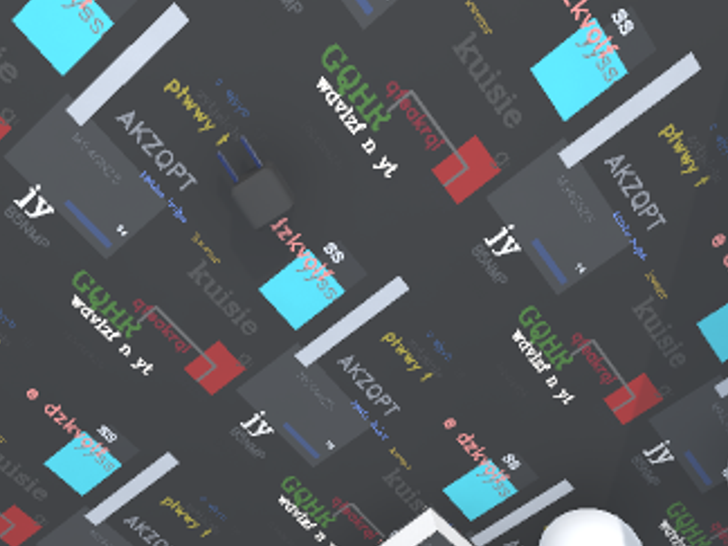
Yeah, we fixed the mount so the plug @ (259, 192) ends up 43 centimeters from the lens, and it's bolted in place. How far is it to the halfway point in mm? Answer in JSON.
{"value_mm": 215}

